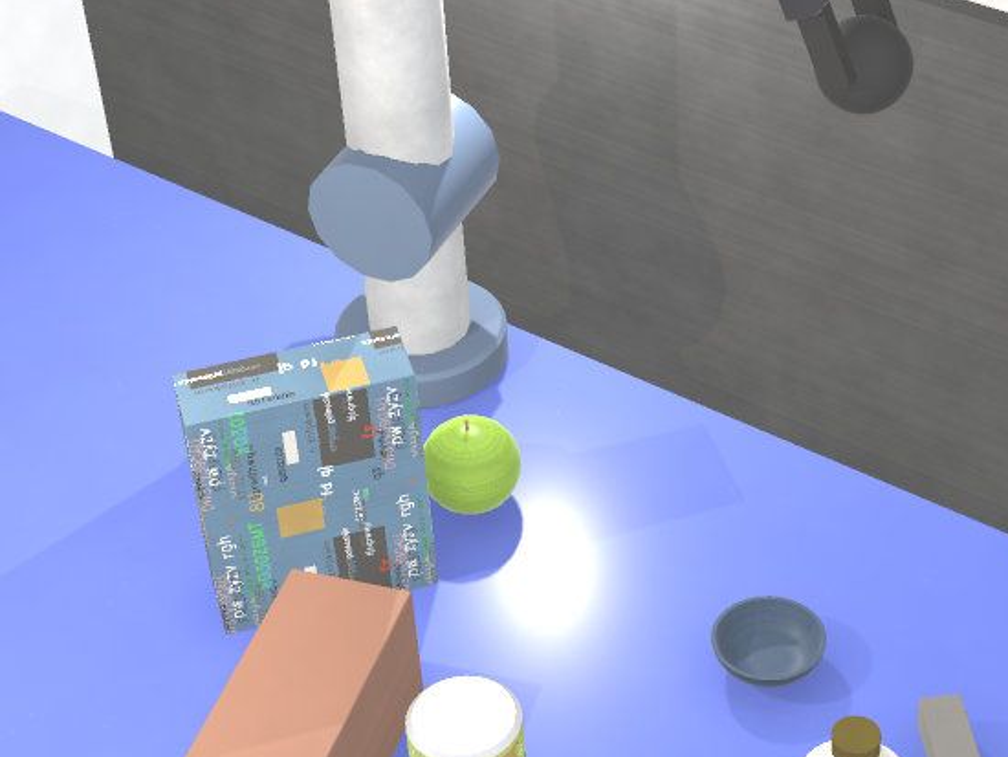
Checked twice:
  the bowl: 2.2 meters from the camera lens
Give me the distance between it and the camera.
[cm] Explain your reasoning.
Distance from the camera ≈ 220.0 cm (your figure)
So the depth is 220.0 cm.
